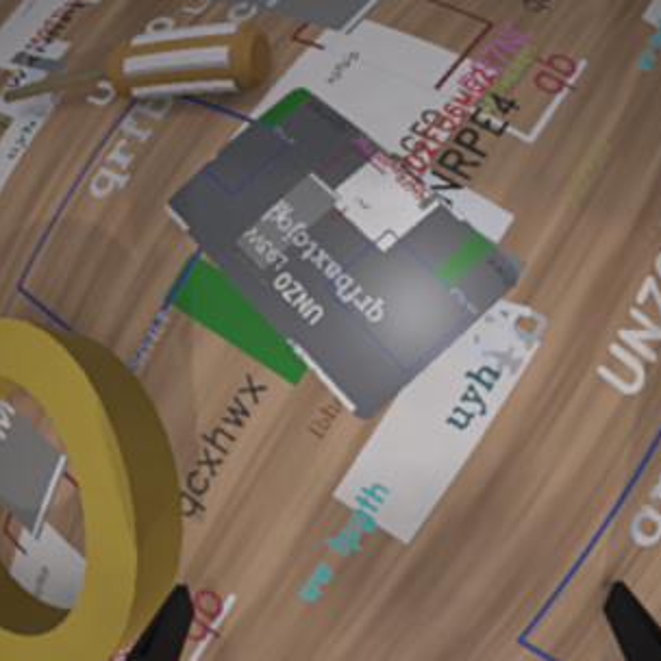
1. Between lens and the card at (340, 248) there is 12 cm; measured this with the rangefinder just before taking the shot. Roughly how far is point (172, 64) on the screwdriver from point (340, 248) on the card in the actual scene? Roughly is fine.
7 cm.
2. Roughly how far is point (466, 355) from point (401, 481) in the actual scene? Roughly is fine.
3 cm.
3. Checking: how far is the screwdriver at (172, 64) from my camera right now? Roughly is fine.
12 cm.
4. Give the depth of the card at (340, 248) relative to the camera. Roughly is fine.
12 cm.
